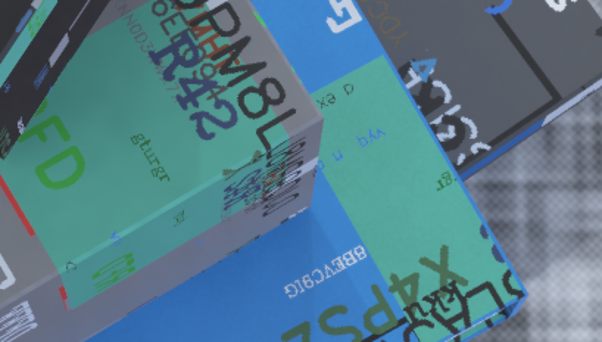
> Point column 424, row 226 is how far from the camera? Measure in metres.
0.55
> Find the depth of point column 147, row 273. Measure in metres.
0.513
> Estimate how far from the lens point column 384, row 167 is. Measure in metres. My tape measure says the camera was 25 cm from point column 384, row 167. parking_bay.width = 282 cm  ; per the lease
0.25
